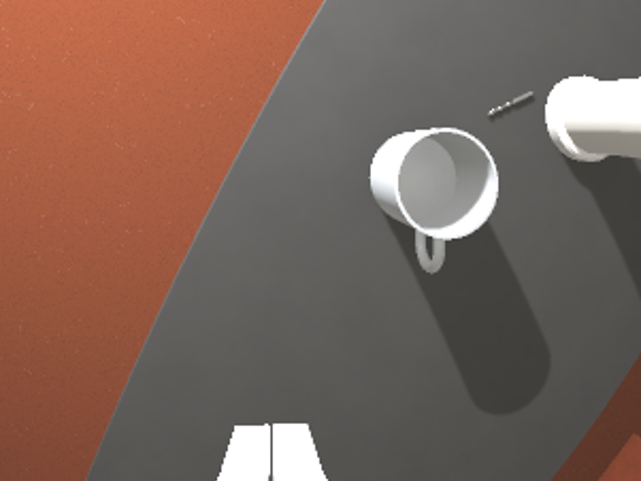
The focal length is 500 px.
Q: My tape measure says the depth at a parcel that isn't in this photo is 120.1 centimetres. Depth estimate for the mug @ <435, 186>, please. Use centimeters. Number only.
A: 48.3
